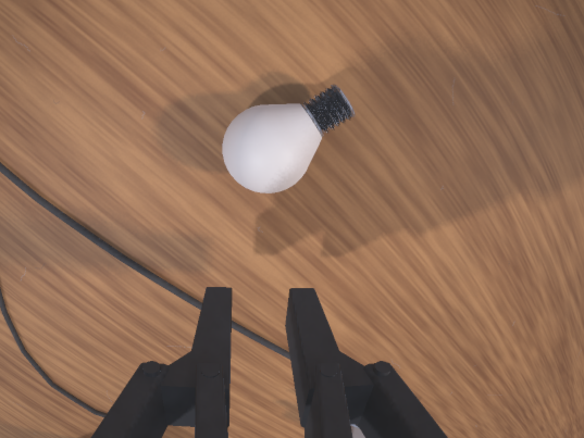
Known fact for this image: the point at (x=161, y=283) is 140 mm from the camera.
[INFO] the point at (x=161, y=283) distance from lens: 140 mm
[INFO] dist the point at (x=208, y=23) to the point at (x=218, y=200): 61 mm
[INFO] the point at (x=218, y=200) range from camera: 132 mm
